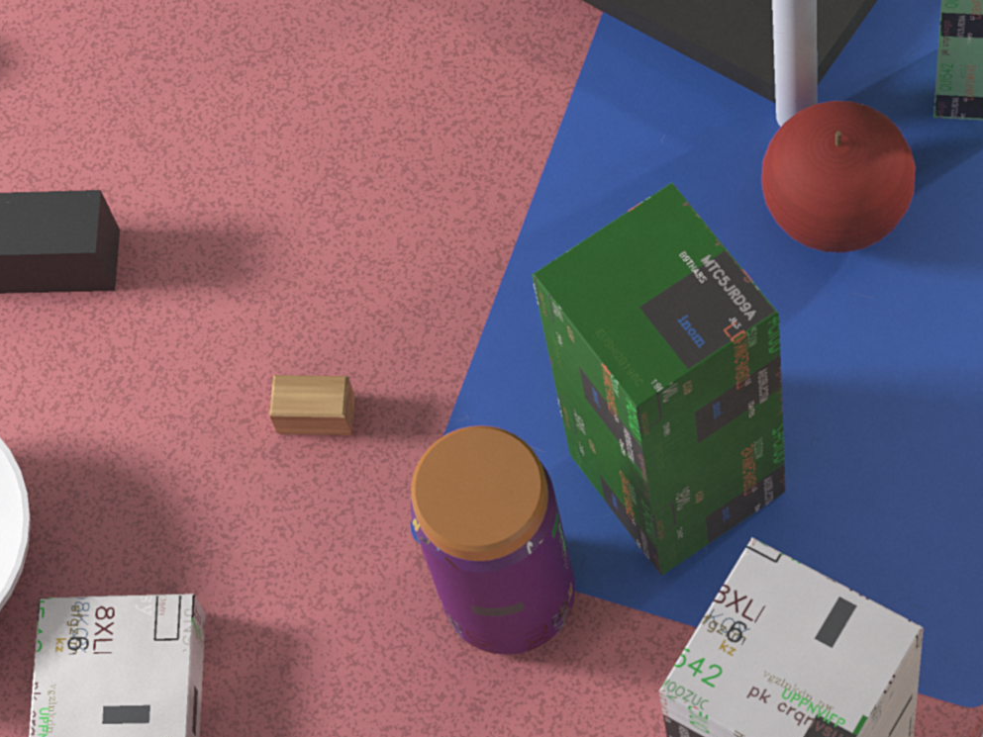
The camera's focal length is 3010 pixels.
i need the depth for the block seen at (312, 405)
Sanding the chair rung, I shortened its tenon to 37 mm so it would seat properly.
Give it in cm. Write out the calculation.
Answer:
Physical size ≈ 3.9 cm
Endpoints: (270, 404), (354, 405)
Size in the image = √((354 − 270)² + (405 − 404)²) = 84 px
Distance from the camera = focal length × physical size ÷ size in the image = 3010 × 3.9 ÷ 84 = 139.8 cm
